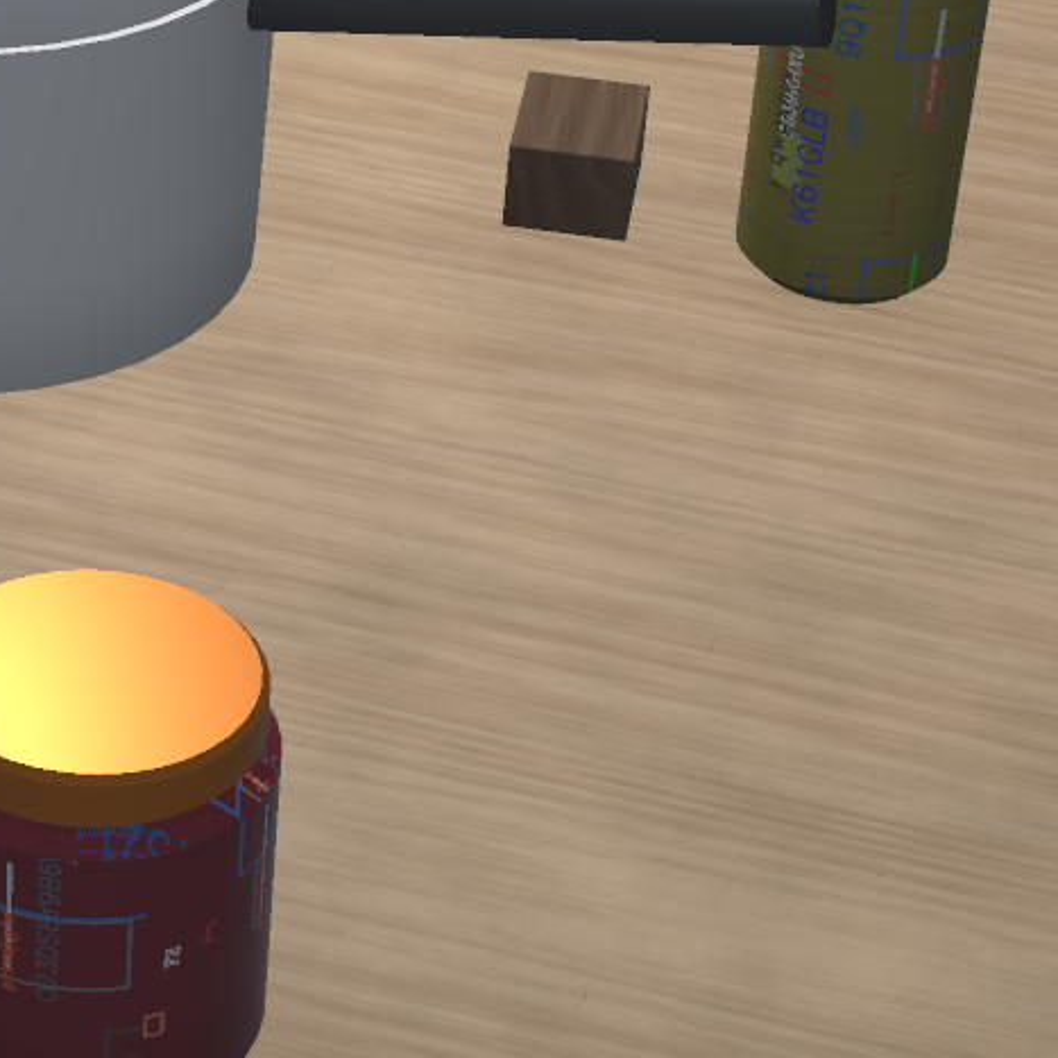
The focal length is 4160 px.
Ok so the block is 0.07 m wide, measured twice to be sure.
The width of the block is 0.07 m.
